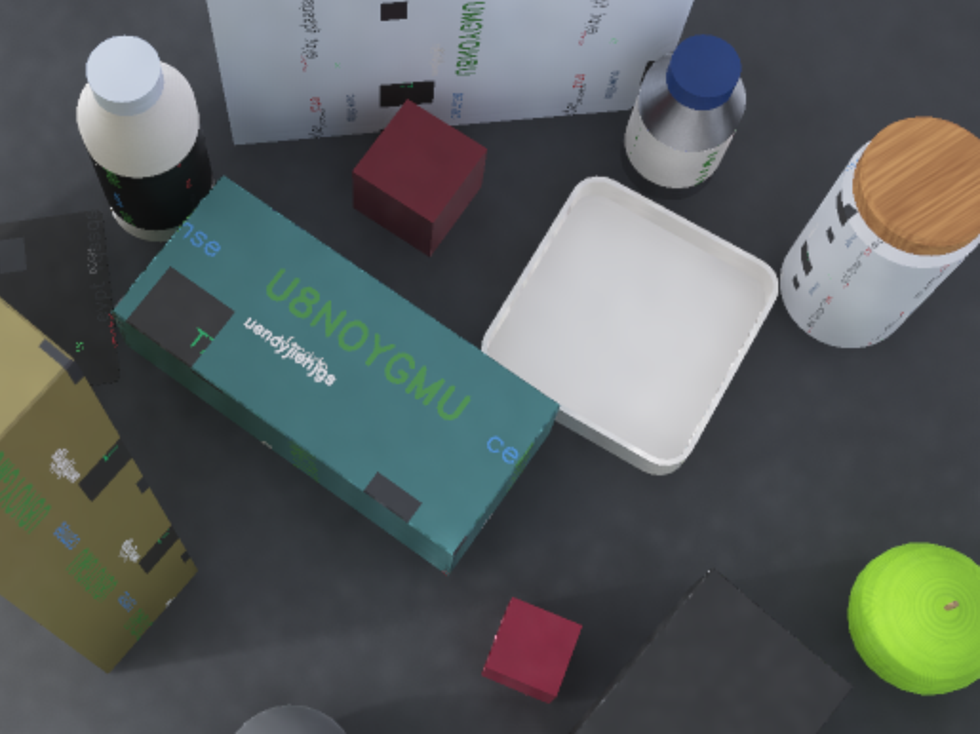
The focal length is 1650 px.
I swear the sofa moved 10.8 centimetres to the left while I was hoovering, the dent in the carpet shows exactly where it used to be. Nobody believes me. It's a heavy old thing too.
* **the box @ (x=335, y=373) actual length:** 18.3 centimetres
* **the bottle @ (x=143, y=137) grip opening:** 4.8 centimetres
